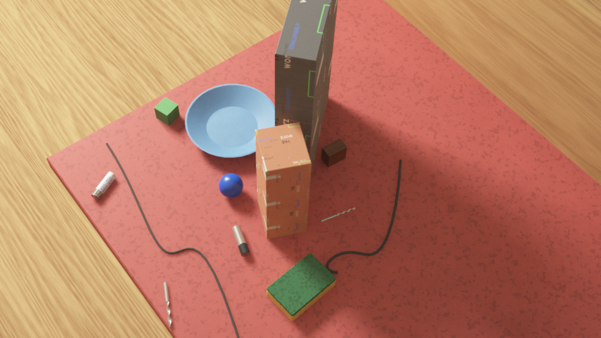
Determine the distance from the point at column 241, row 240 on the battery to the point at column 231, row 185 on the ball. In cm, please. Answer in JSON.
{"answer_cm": 9}

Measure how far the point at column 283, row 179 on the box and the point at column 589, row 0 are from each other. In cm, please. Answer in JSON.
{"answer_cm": 184}

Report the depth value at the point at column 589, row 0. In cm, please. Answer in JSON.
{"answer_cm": 246}

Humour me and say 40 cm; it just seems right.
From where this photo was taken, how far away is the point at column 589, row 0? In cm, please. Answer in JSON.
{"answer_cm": 246}

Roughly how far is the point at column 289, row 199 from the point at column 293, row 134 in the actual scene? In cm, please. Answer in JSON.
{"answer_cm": 10}

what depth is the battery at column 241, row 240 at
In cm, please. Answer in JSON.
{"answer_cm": 114}

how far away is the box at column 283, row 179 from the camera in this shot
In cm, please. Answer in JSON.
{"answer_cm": 102}

